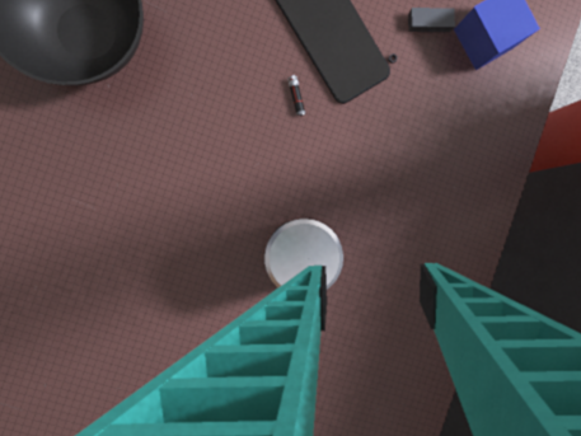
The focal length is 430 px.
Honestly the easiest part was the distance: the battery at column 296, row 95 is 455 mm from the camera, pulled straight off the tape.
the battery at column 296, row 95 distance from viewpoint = 455 mm.
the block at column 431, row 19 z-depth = 454 mm.
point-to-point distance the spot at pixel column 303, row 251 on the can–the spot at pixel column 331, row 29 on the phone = 245 mm.
